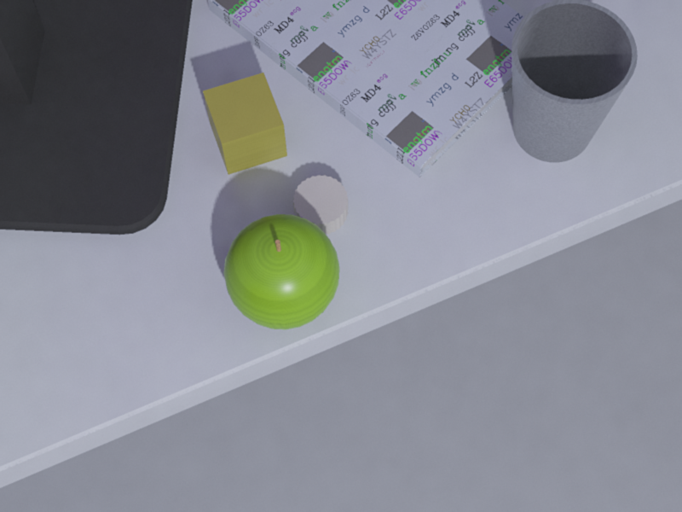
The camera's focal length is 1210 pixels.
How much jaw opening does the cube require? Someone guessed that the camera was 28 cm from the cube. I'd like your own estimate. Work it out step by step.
Depth: about 71.4 cm
Endpoints: (213, 133), (278, 112)
Apparent size = sqrt((278 - 213)^2 + (133 - 112)^2) = 68 px
Actual size = depth * apparent size / focal length = 71.4 * 68 / 1210 = 4.0 cm
